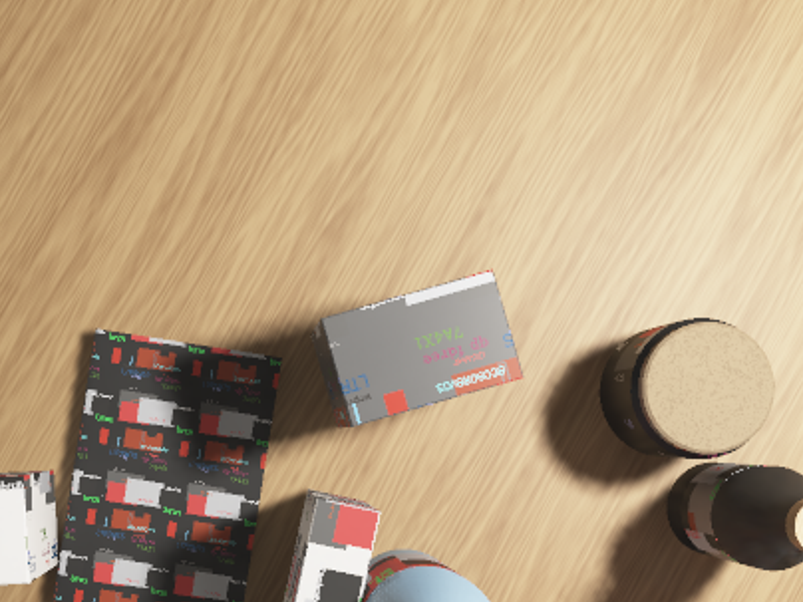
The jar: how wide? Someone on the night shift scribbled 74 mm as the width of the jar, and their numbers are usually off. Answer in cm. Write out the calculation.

Distance from the camera ≈ 107.5 cm
Endpoints: (687, 320), (687, 457)
Size in pixels = 457 − 320 = 137 px
Focal length ≈ 1850 px
Actual size = distance from the camera × size in pixels ÷ focal length = 107.5 × 137 ÷ 1850 = 8.0 cm
